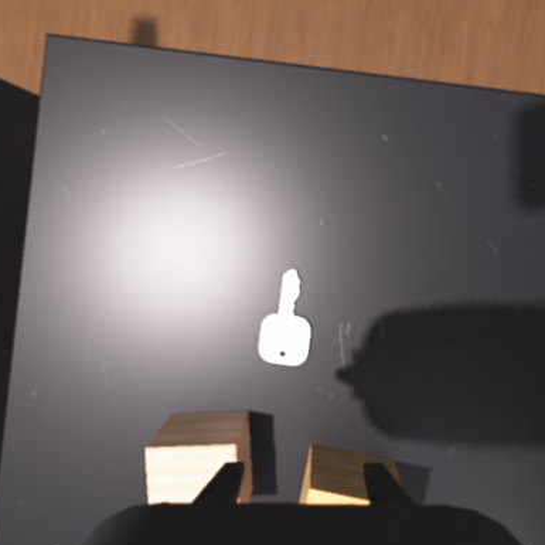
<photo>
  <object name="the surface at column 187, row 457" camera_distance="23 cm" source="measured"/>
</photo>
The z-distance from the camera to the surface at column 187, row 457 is 23 cm.
